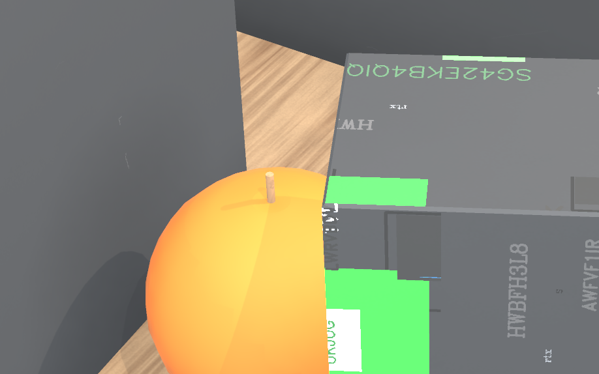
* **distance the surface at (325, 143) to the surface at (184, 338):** 6.9 inches
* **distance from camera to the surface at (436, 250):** 19.1 inches
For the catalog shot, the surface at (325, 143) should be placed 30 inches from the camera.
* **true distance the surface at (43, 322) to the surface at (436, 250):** 7.5 inches
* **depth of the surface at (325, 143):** 30.5 inches
